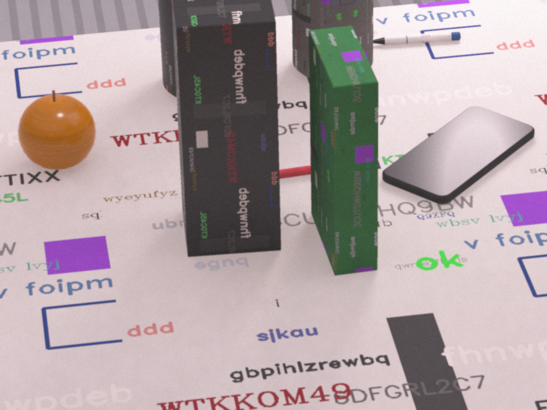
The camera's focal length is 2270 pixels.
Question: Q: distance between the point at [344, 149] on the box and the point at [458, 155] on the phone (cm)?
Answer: 22

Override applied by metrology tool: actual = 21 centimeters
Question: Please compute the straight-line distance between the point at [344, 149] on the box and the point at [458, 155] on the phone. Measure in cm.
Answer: 21

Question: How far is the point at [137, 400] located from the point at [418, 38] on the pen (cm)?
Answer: 55

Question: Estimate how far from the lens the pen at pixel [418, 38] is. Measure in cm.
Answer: 200

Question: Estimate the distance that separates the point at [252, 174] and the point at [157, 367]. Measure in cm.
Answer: 17

